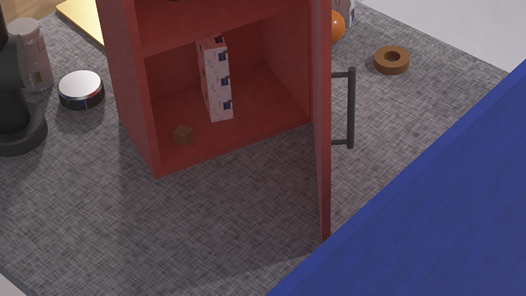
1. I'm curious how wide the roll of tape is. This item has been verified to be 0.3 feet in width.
0.3 feet
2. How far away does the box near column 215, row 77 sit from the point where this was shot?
7.5 feet
